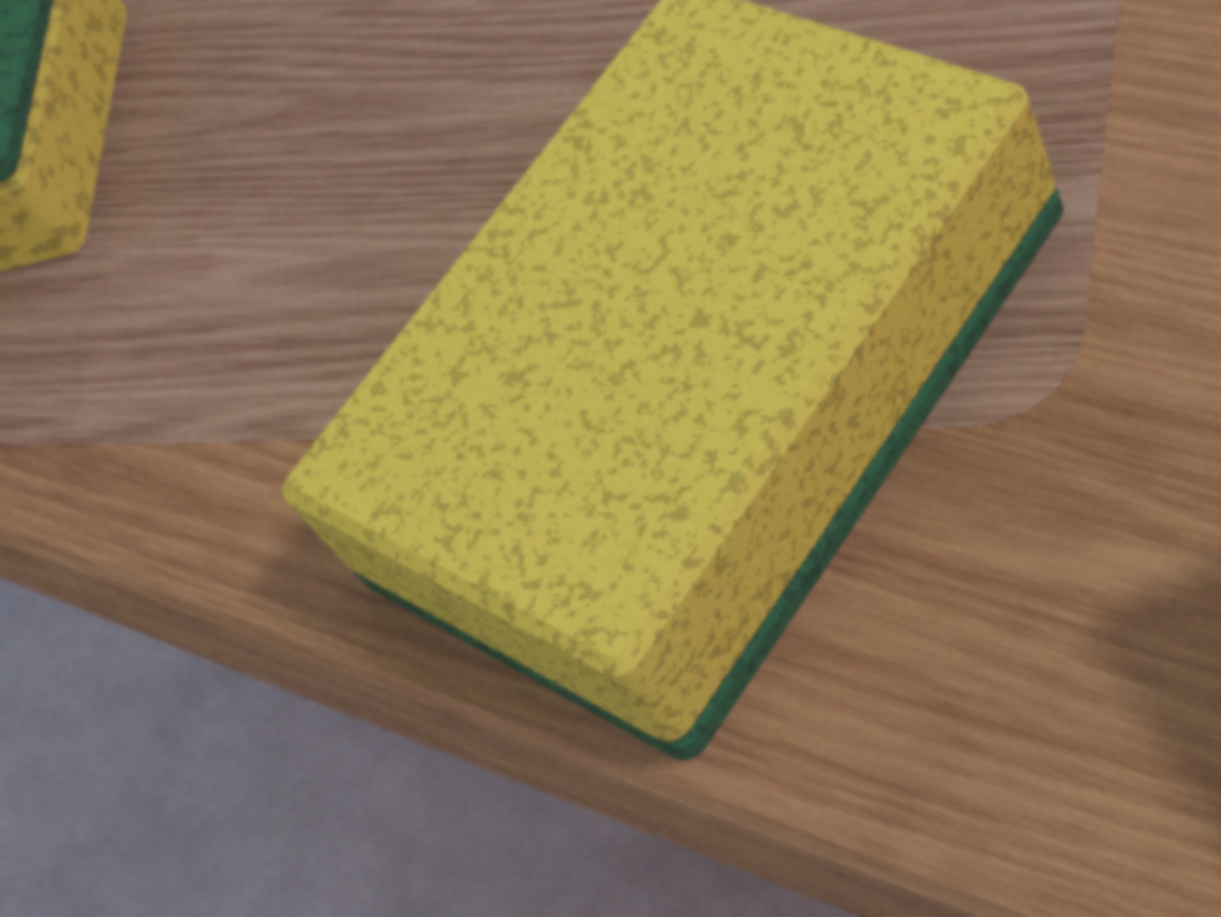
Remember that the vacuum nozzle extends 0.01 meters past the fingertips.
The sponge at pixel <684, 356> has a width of 0.076 meters.
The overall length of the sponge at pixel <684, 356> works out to 0.114 meters.
